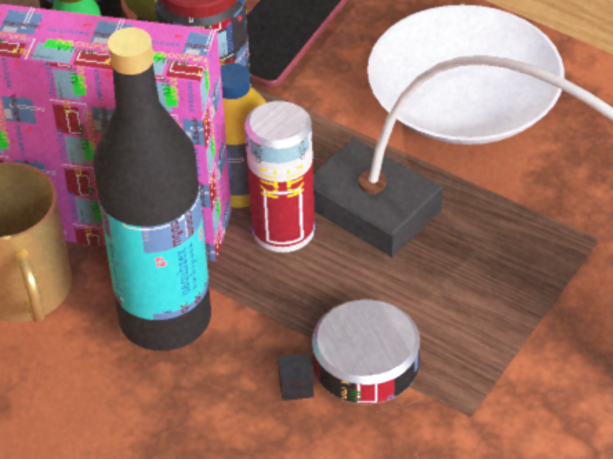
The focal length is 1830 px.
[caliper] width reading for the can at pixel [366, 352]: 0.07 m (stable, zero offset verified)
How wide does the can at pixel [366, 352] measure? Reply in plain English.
Width-wise, the can at pixel [366, 352] comes in at 0.07 m.
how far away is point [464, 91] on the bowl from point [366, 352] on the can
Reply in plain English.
The direct distance between point [366, 352] on the can and point [464, 91] on the bowl works out to 0.29 m.
